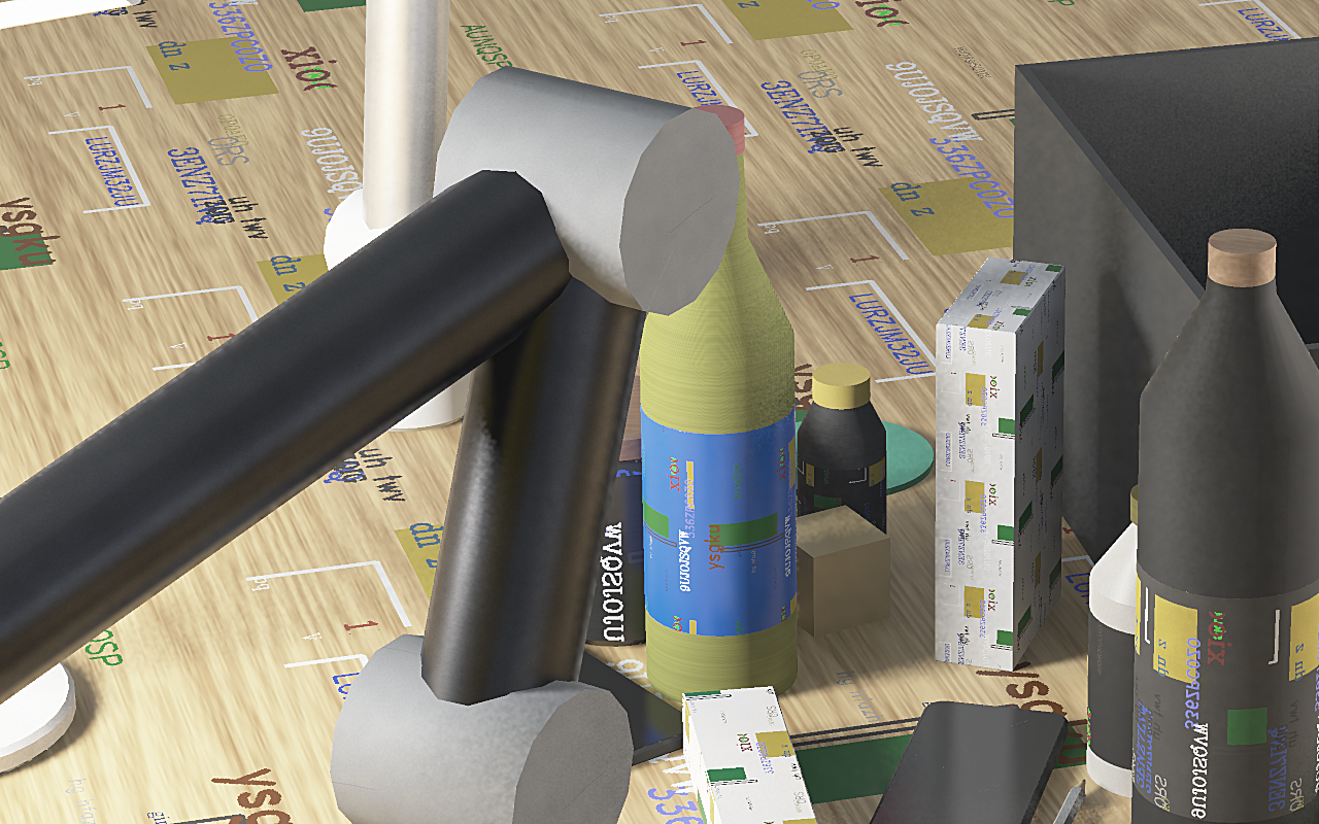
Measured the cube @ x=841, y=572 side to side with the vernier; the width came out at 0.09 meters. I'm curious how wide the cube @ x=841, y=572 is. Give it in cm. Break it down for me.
True span ≈ 9.0 cm (as stated)
There's nothing to calculate: the width is 9.0 cm.
